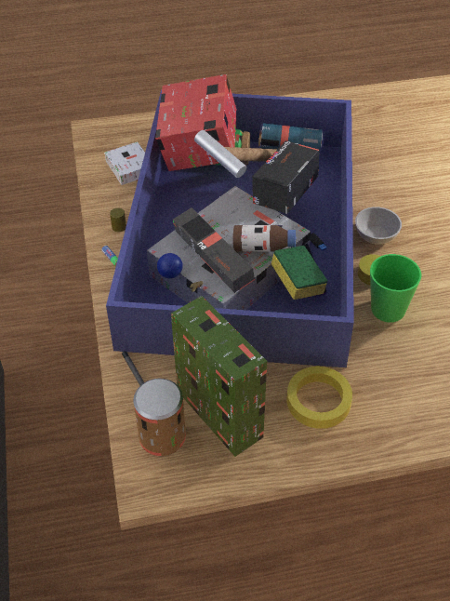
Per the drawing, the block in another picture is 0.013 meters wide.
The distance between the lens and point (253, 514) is 2.2 meters.
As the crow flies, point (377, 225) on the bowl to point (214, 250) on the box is 0.4 meters.
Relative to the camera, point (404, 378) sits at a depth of 1.4 meters.
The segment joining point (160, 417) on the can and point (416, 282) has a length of 0.5 meters.
